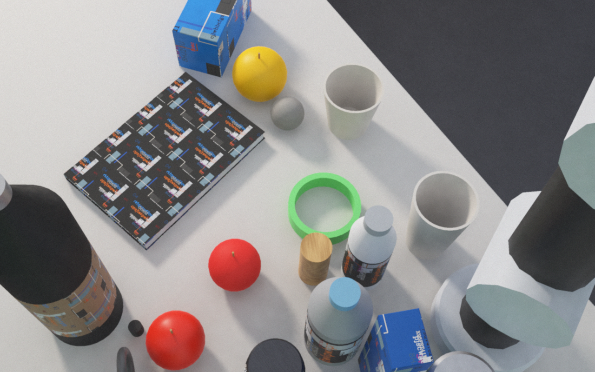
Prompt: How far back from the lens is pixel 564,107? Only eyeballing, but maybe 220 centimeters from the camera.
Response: 176 centimeters

